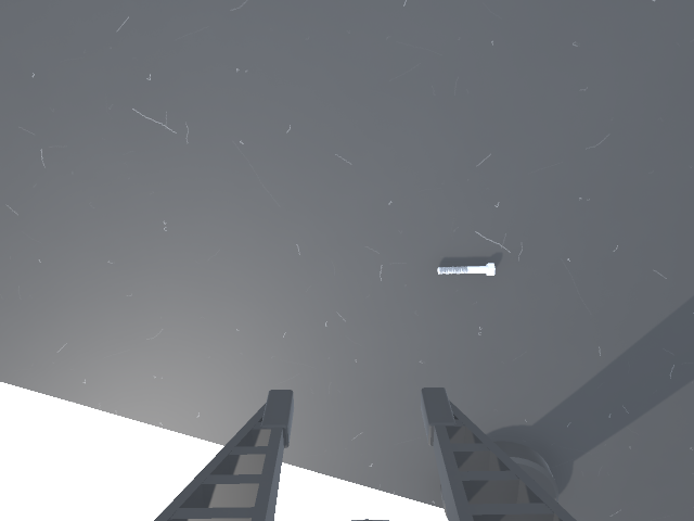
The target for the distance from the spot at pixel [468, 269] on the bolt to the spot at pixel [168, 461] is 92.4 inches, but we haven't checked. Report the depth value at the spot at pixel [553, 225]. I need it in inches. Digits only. 13.9
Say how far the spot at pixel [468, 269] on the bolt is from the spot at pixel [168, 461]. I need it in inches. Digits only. 59.9
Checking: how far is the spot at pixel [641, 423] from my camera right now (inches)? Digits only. 16.3
